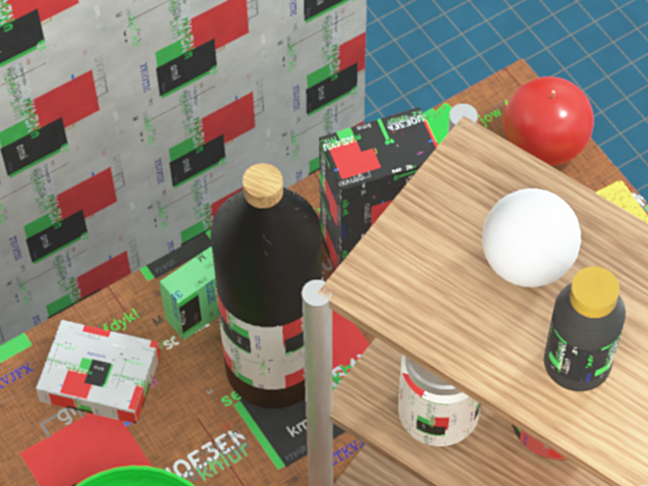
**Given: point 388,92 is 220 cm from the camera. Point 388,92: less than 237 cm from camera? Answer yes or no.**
Yes.

